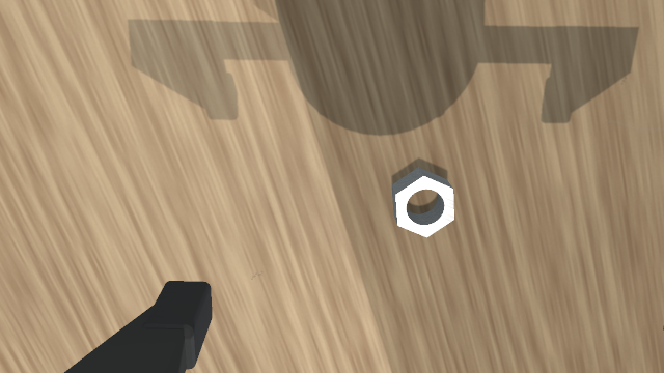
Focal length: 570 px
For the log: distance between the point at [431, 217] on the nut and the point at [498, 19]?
2.7 inches

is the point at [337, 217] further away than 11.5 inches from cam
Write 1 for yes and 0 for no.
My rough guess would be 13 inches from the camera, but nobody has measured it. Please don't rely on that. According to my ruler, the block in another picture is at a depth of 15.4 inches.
0

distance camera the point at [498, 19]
7.1 inches

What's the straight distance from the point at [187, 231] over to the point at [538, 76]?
5.2 inches

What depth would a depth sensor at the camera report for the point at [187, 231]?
7.9 inches

